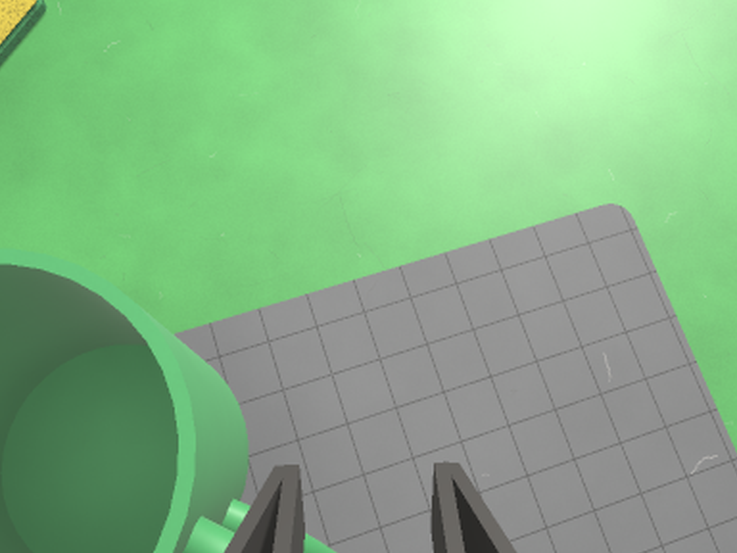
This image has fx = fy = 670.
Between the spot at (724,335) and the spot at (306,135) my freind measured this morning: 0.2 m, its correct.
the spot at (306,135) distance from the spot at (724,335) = 0.2 m.
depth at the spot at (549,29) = 0.32 m.
